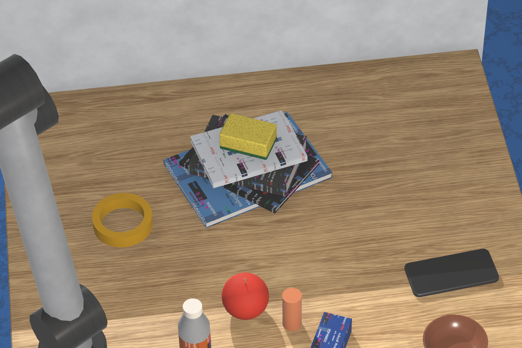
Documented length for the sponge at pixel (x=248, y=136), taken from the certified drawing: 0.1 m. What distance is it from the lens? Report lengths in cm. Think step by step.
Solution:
Actual size ≈ 10.0 cm (your figure)
Edge pixels: (221, 129), (274, 142)
Size in the image = √((274 - 221)² + (142 - 129)²) = 55 px
Focal length ≈ 1790 px
Depth = focal length × actual size / size in the image = 1790 × 10.0 / 55 = 325.5 cm
